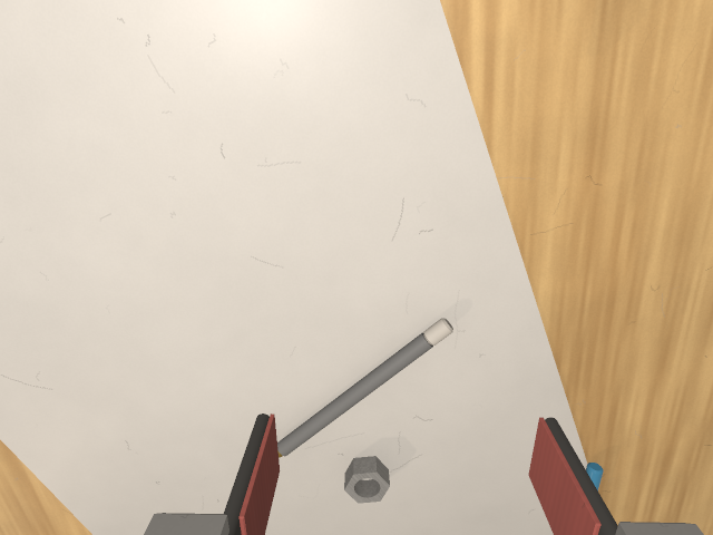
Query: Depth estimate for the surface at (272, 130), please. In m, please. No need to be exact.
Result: 0.16
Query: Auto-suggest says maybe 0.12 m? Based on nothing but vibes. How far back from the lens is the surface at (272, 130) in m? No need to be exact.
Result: 0.16
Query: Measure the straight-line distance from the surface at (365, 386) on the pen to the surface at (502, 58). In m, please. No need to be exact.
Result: 0.14
